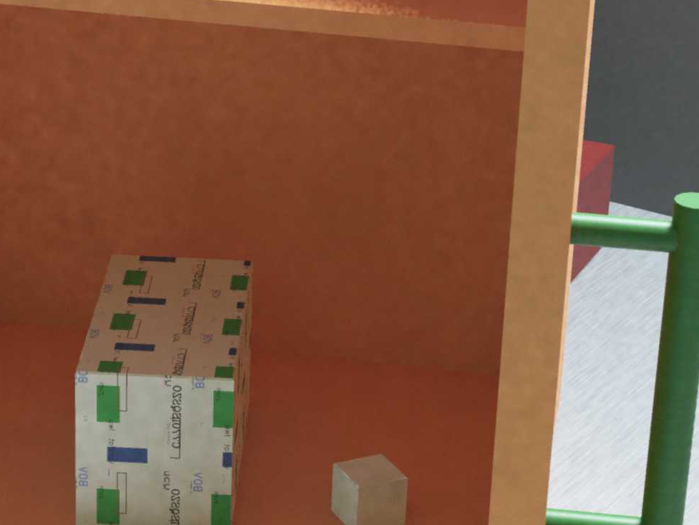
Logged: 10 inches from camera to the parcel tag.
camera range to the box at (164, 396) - 38.8 inches
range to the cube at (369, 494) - 39.8 inches
